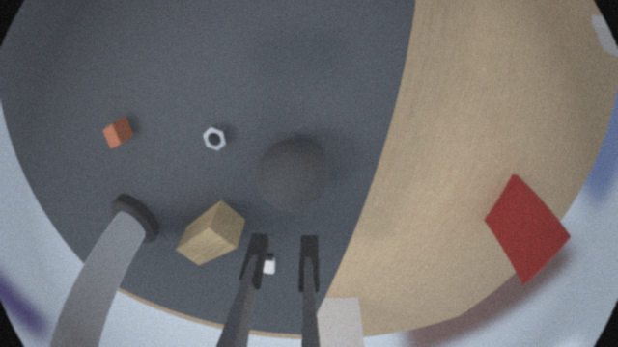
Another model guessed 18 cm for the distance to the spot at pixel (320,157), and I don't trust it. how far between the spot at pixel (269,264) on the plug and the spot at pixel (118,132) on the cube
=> Around 25.4 cm.
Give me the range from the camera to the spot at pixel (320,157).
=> Around 14.7 cm.
